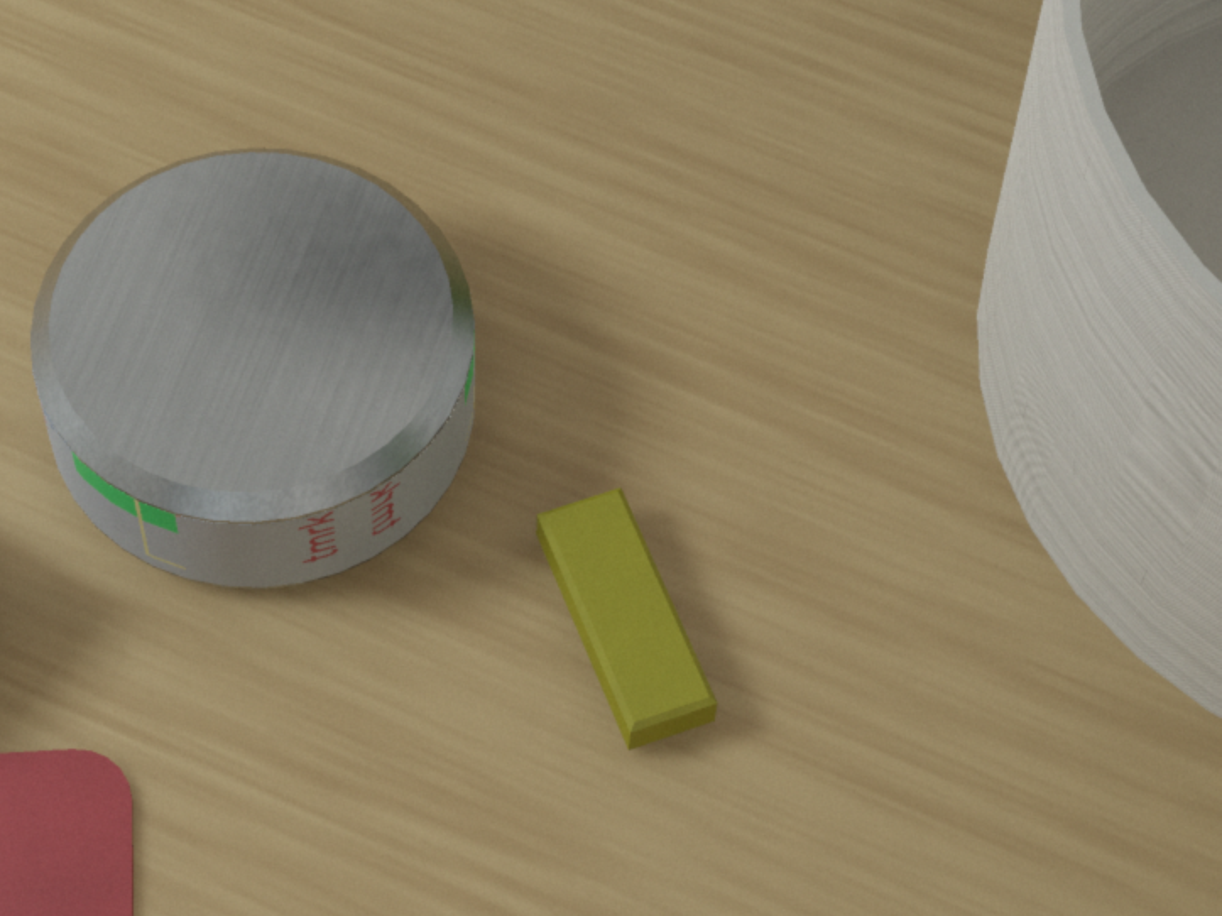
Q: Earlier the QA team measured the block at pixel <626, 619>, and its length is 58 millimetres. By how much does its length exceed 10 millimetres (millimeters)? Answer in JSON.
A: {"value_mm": 48}
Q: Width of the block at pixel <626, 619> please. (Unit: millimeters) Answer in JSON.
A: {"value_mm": 22}
